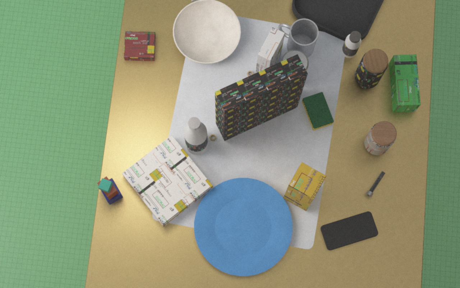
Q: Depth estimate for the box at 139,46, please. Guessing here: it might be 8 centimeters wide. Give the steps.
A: Real size: about 8.5 cm
Endpoints: (124, 45), (155, 46)
Size in pixels = sqrt((155 - 124)^2 + (46 - 45)^2) = 31 px
Focal length: about 850 px
Depth = focal length * real size / size in pixels = 850 * 8.5 / 31 = 233.1 cm
